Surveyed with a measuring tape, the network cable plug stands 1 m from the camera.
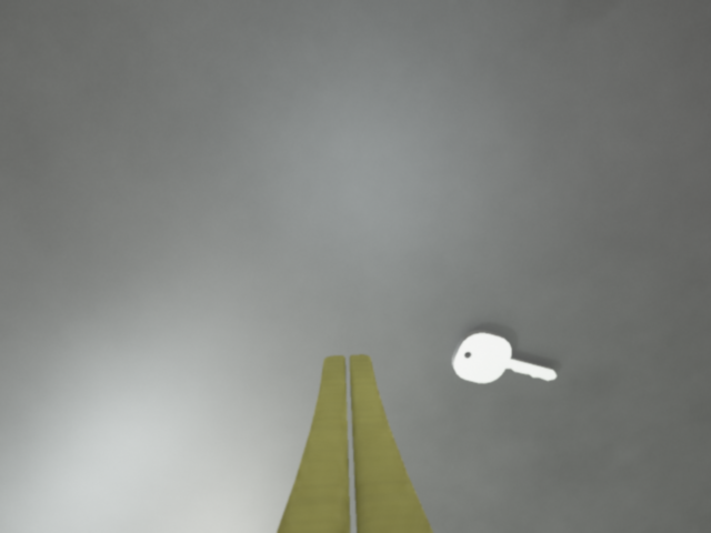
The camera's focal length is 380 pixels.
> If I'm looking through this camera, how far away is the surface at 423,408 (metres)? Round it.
Roughly 0.2 m.
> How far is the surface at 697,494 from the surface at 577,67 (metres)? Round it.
Roughly 0.26 m.
